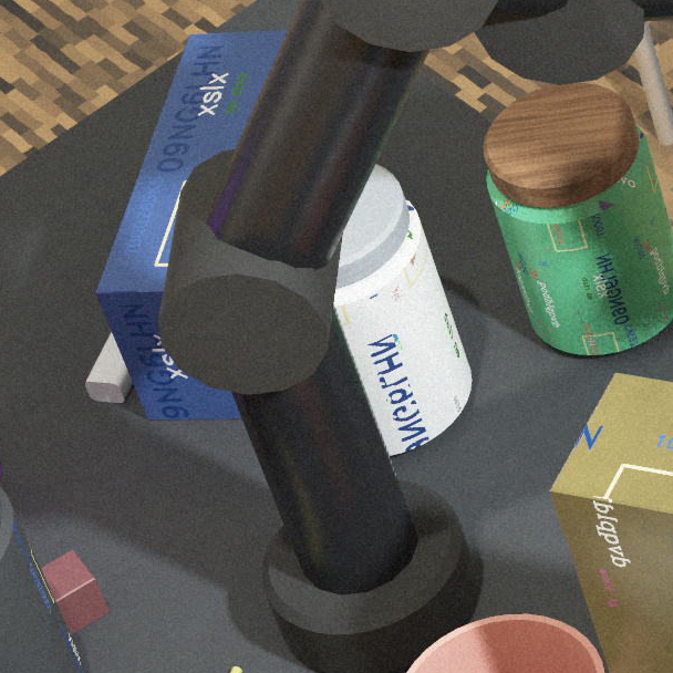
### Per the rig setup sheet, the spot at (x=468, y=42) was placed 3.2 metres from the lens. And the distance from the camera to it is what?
3.2 metres

